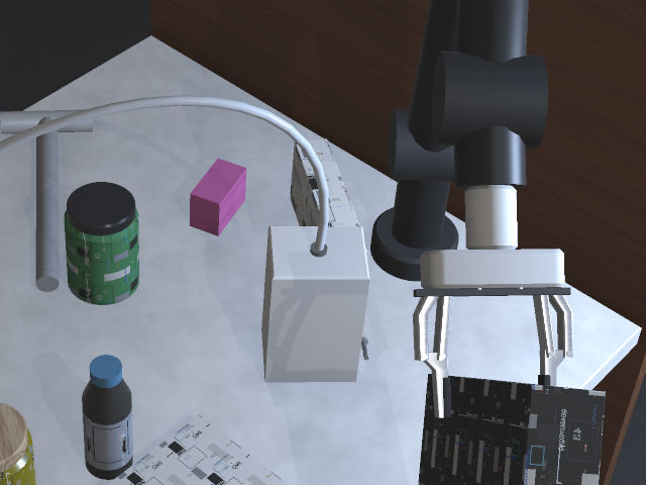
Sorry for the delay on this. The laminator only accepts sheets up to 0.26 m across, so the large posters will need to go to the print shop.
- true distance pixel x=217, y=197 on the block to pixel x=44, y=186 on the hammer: 0.2 m
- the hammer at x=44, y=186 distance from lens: 1.77 m
